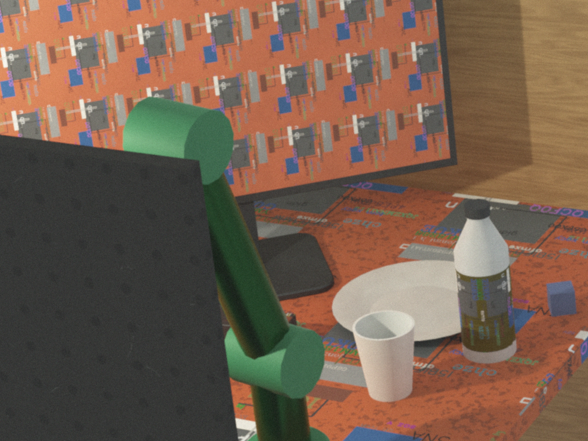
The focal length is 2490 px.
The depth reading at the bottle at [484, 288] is 2.91 meters.
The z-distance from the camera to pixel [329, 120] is 3.16 meters.
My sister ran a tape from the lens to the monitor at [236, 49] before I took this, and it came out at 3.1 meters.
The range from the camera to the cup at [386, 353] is 2.87 meters.
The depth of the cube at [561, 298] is 3.04 meters.
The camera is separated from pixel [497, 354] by 2.96 meters.
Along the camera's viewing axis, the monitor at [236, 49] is 3.1 meters out.
